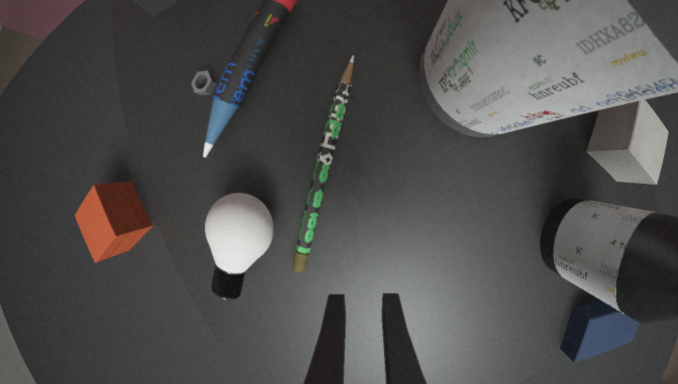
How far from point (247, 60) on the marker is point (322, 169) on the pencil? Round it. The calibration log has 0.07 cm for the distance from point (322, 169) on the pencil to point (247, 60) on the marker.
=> About 0.07 m, going by the photo. Is 0.07 cm a typo?
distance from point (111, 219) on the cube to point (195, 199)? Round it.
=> About 0.06 m
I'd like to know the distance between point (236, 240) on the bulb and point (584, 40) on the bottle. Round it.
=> About 0.13 m
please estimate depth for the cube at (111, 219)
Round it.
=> About 0.13 m
